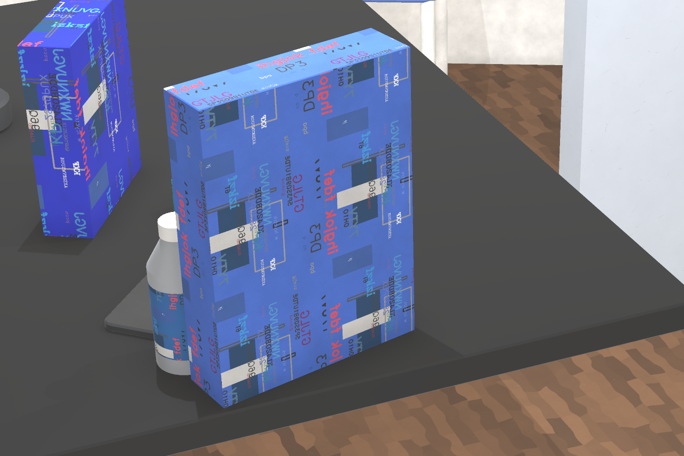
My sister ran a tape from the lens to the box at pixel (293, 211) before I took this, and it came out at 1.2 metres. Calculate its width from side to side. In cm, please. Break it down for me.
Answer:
Distance from the camera ~ 120.0 cm (from the question)
Edges: (177, 229), (412, 207)
Apparent span = sqrt((412 - 177)**2 + (229 - 207)**2) = 236 px
Focal length ~ 1590 px
Real span = distance from the camera * apparent span / focal length = 120.0 * 236 / 1590 = 17.8 cm
